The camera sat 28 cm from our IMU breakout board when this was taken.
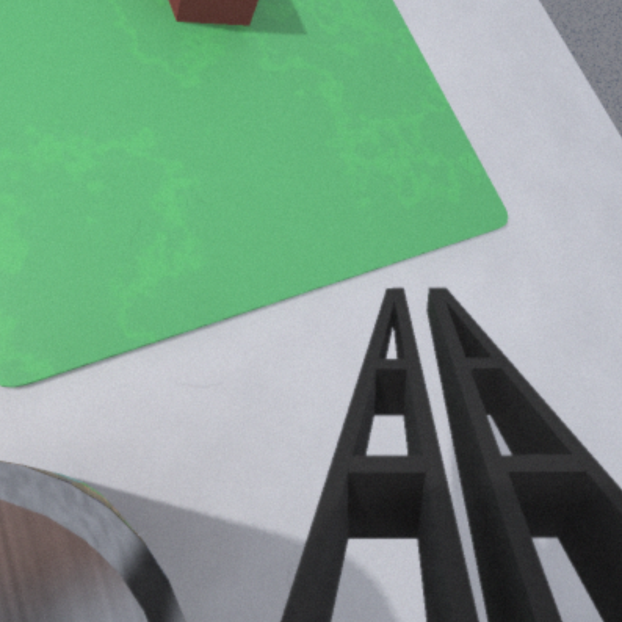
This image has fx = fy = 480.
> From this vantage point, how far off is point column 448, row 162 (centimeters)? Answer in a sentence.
The depth of point column 448, row 162 is 27.2 cm.
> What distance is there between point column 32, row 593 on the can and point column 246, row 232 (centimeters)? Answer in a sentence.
A string stretched from point column 32, row 593 on the can to point column 246, row 232 would measure 16.1 cm.
